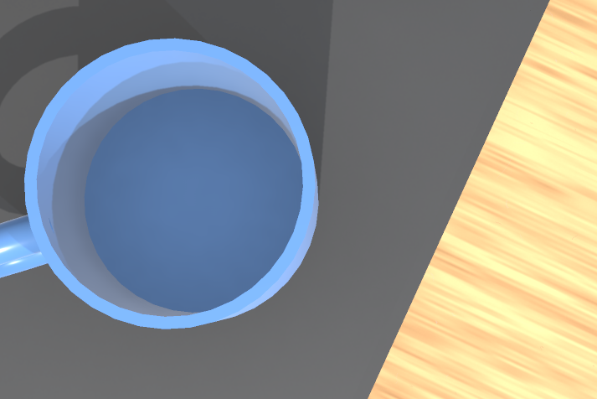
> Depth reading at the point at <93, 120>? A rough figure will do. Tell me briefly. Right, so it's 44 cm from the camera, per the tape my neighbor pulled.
The camera is 44 cm from the point at <93, 120>.
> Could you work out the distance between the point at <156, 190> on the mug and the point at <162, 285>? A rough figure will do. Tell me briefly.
Straight line: 3 cm.
